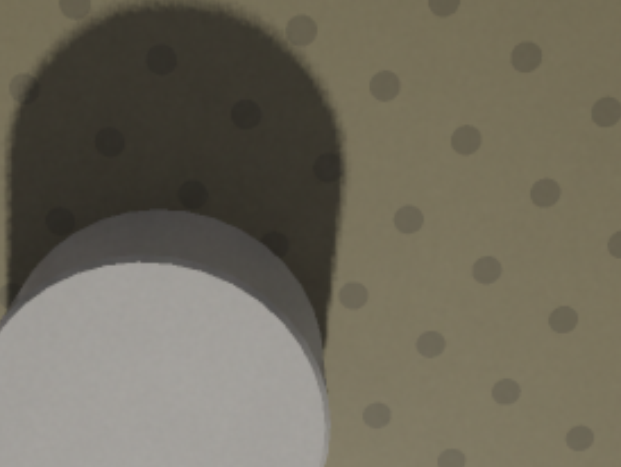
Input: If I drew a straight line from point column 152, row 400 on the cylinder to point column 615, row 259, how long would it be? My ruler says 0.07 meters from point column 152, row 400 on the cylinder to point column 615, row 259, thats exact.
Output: 0.07 meters, as you mentioned.
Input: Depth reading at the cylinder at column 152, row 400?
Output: It's 0.138 meters away.
